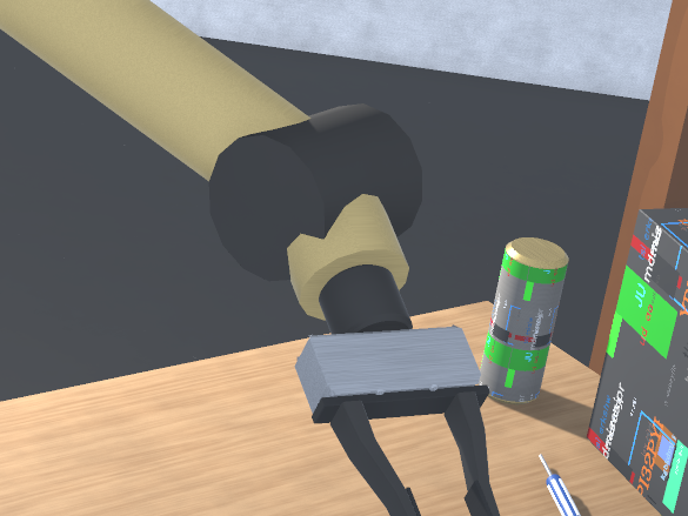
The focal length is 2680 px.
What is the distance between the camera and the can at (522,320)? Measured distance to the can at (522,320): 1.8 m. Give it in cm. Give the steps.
Distance: about 180.0 cm, as given
Answer: 180.0 cm
